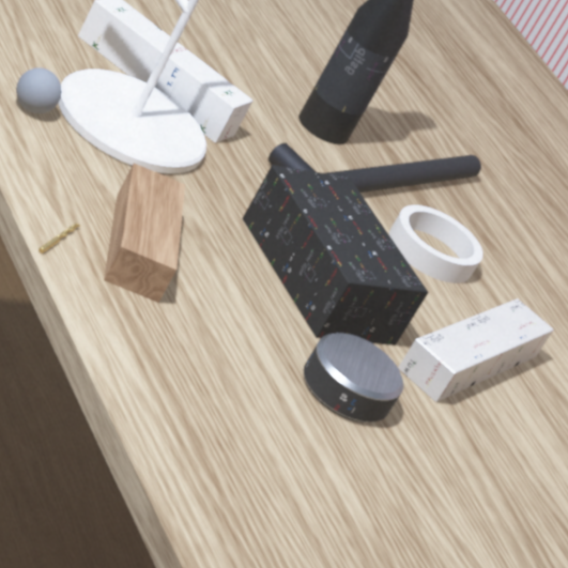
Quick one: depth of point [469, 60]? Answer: 2.52 m.
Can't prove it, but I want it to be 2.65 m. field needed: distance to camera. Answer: 2.52 m.
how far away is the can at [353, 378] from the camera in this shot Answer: 1.73 m.
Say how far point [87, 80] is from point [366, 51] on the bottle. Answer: 0.3 m.
